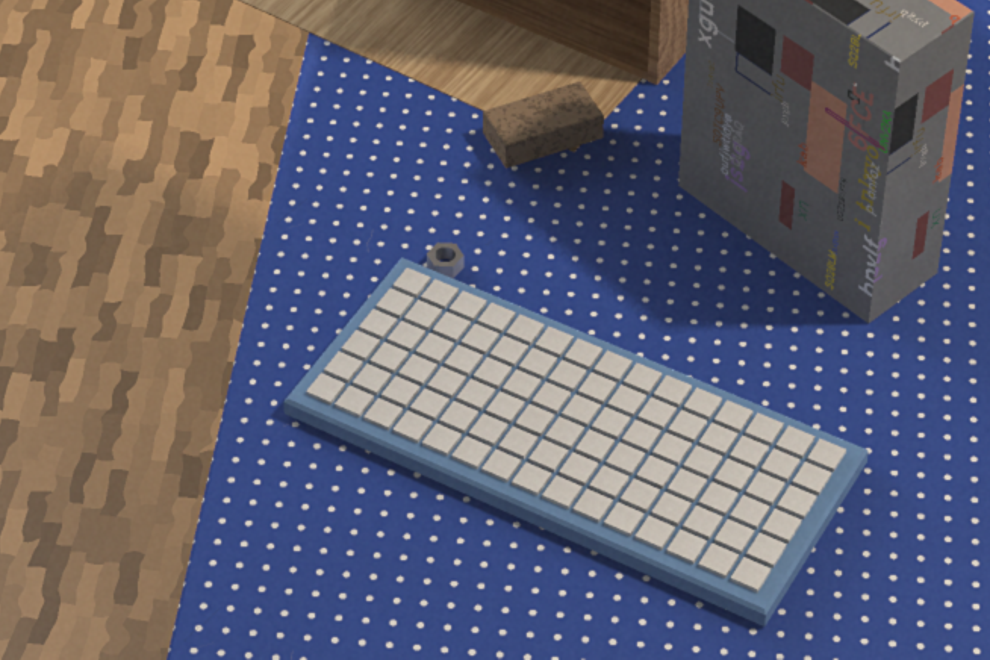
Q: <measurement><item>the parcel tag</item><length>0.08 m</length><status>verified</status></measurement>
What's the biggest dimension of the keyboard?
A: 0.3 m
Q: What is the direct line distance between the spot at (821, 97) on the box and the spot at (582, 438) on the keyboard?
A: 0.23 m
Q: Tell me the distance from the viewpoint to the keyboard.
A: 1.66 m
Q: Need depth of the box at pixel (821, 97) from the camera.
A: 1.66 m
